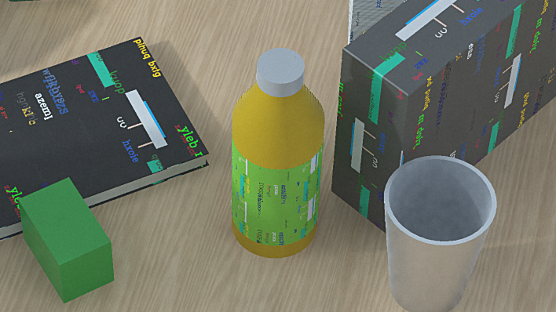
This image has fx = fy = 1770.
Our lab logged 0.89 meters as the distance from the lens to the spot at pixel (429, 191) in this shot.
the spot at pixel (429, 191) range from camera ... 0.89 meters
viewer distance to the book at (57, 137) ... 0.957 meters
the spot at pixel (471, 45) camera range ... 0.866 meters
